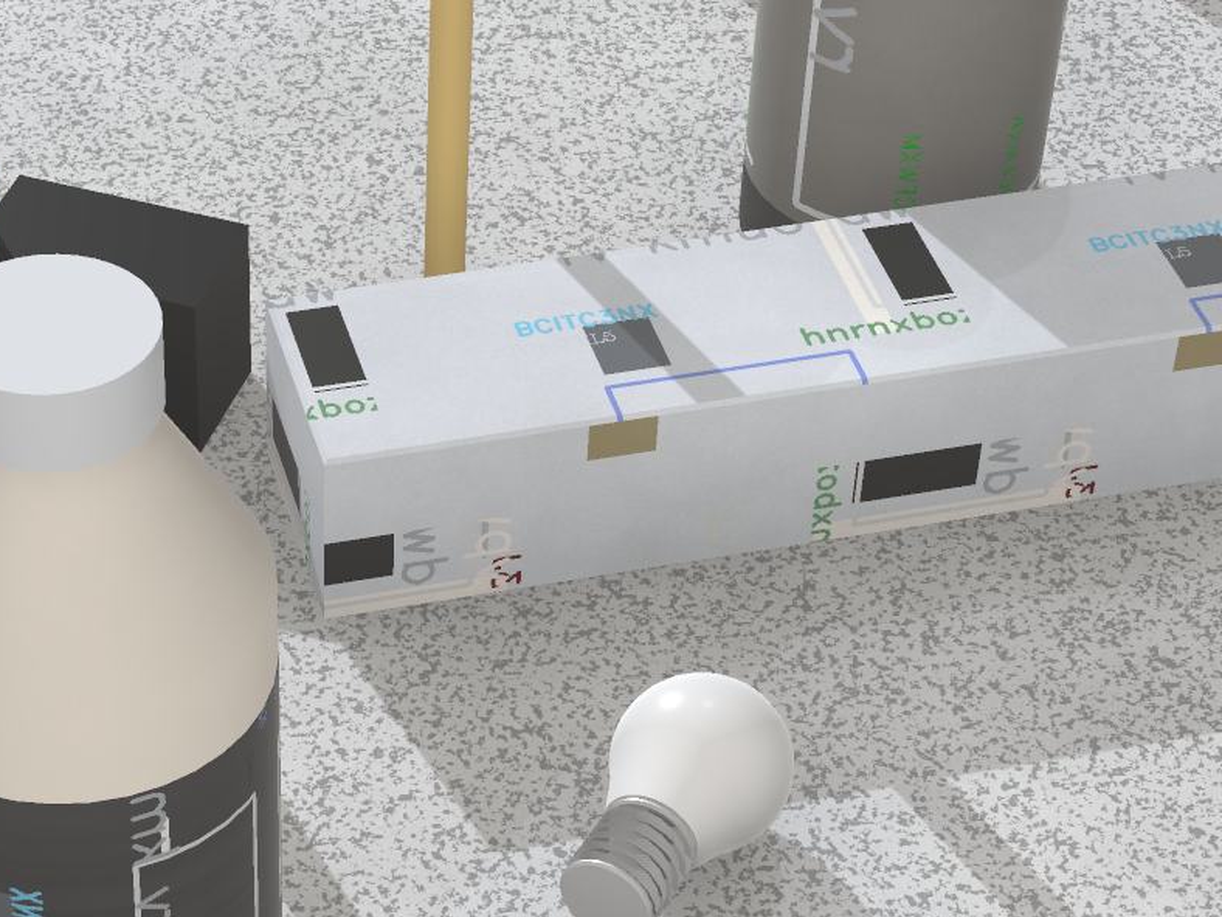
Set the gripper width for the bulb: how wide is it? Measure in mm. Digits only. 26
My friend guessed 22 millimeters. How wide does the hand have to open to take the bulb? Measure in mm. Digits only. 26
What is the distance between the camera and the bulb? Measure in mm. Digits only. 587
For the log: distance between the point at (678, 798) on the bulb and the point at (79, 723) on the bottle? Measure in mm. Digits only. 136
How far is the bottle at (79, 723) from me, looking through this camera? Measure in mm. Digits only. 488
